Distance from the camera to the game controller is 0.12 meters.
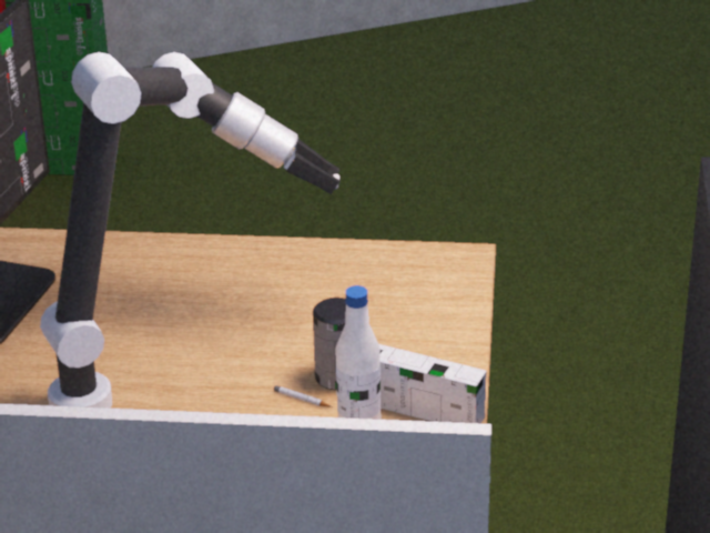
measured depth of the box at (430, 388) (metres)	2.5
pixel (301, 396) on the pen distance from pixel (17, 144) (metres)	0.6
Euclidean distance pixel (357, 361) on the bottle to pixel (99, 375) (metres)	0.4
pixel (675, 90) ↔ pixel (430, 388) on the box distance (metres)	3
